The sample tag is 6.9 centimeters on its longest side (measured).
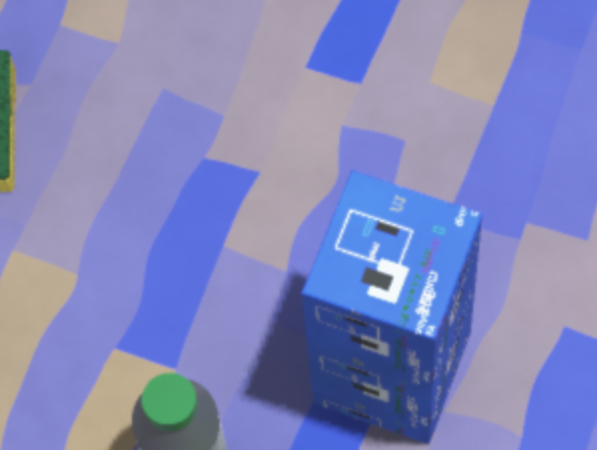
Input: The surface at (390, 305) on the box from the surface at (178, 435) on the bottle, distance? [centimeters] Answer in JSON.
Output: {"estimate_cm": 15.4}
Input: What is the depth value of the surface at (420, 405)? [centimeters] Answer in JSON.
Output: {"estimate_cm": 127.1}
